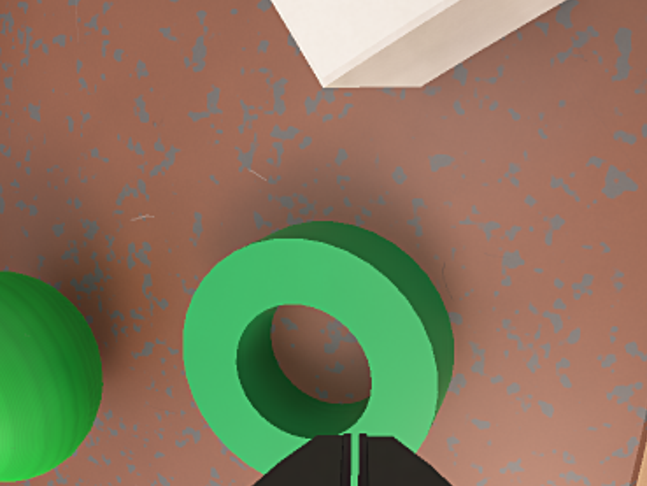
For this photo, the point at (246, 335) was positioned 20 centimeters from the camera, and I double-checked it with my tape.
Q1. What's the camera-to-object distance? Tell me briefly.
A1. Based on your figure, 20 centimeters.

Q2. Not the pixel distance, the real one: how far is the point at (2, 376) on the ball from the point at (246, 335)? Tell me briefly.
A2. 7.5 centimeters

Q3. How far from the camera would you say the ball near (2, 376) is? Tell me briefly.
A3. Depth: 18.9 centimeters.

